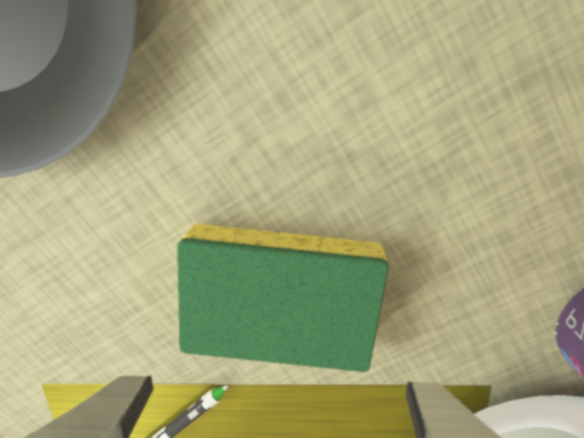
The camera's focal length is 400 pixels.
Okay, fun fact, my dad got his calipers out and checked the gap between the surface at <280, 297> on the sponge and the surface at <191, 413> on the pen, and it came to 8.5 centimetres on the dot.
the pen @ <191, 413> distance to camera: 18.8 centimetres
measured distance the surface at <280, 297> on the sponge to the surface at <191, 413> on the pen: 8.5 centimetres
